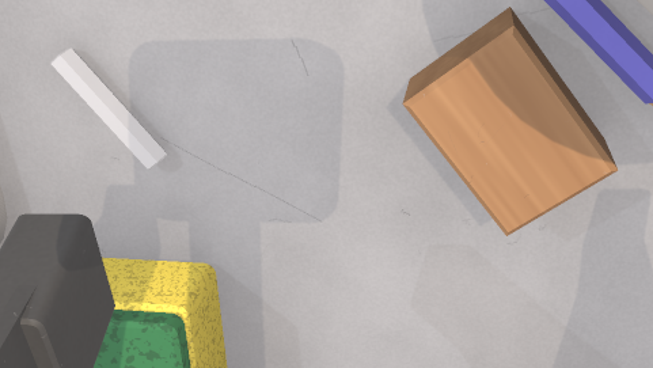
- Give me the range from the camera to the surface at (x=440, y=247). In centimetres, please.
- 17.5 cm
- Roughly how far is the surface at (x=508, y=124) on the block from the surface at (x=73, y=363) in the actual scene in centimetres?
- 8.6 cm
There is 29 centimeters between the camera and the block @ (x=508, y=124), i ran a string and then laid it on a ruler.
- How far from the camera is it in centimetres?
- 29 cm
